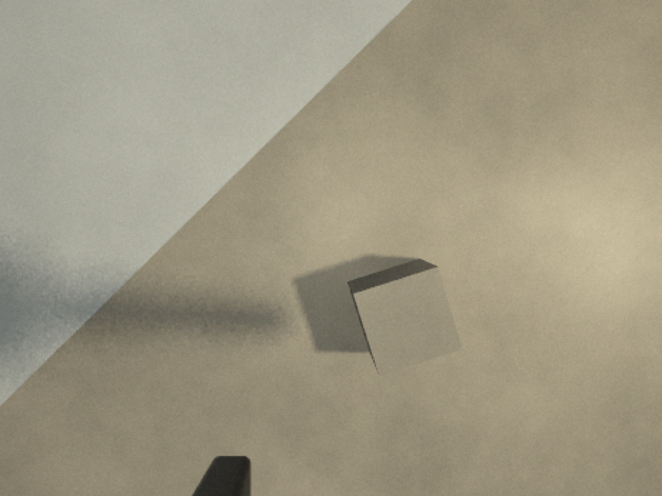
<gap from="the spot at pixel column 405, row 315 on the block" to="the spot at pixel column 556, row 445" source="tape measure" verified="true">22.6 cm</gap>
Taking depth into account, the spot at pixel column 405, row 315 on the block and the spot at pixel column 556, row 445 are 22.6 cm apart.
